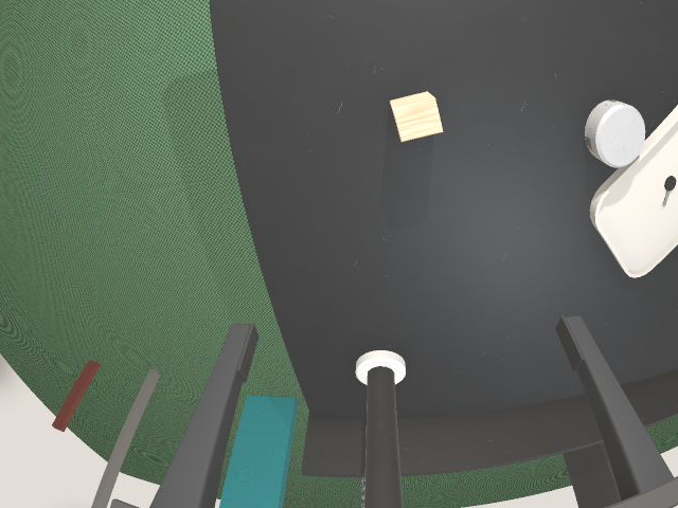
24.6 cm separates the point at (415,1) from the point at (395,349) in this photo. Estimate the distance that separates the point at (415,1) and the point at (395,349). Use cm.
24.6 cm.
